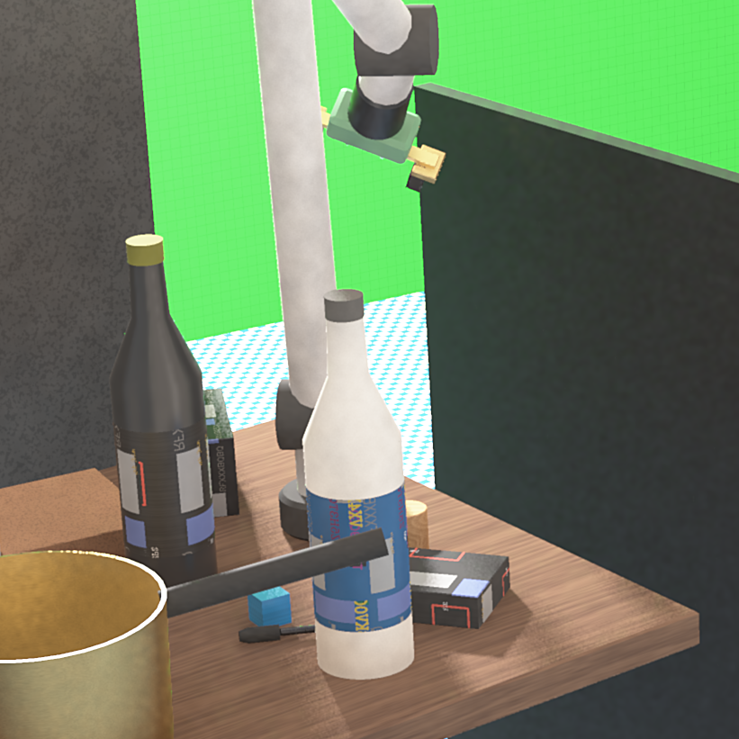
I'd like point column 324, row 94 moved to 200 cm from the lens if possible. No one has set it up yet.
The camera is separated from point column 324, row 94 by 573 cm.
